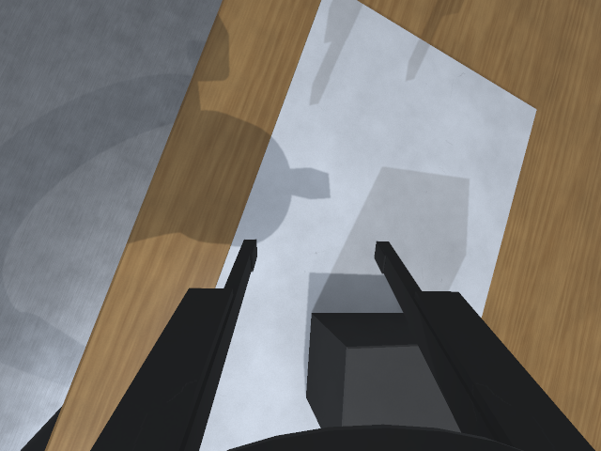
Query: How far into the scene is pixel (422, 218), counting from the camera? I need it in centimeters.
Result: around 24.9 cm
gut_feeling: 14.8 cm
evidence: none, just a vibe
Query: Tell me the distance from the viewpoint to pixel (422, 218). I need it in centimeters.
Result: around 24.9 cm
